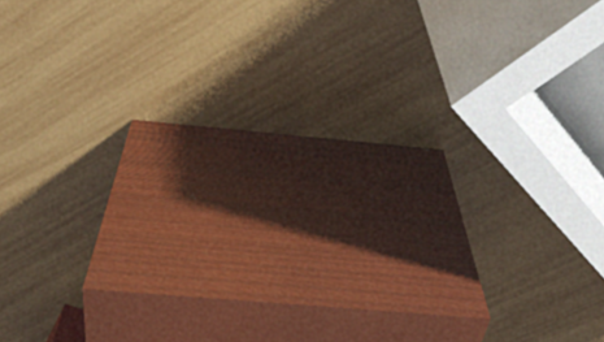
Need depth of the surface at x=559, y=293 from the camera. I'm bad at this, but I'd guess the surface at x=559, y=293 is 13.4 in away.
Approximately 9.8 in.

